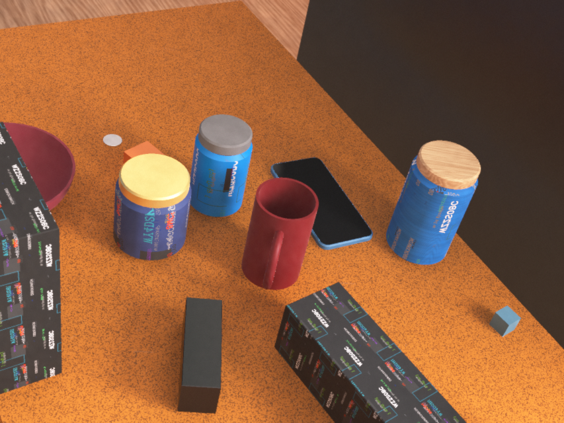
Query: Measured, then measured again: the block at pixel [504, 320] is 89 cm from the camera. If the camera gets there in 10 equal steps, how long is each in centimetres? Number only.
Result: 8.9
